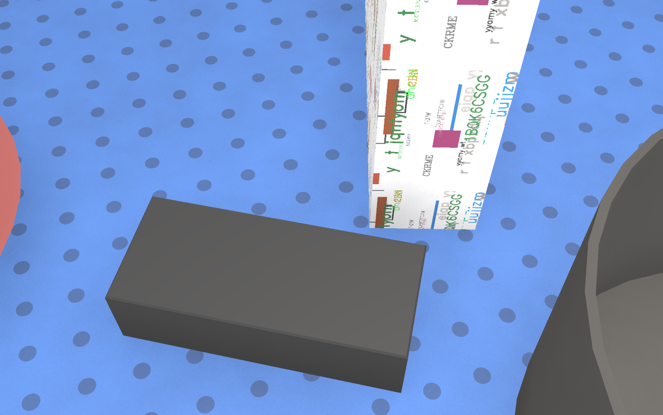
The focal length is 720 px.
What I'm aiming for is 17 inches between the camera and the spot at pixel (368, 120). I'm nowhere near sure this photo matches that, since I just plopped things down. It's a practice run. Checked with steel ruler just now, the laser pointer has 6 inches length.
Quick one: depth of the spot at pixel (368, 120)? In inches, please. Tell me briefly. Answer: The camera is separated from the spot at pixel (368, 120) by 15 inches.
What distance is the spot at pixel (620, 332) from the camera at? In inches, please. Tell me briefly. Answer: The spot at pixel (620, 332) has a depth from the camera of 12 inches.
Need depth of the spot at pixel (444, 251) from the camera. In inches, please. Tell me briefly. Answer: The depth of the spot at pixel (444, 251) is 14 inches.
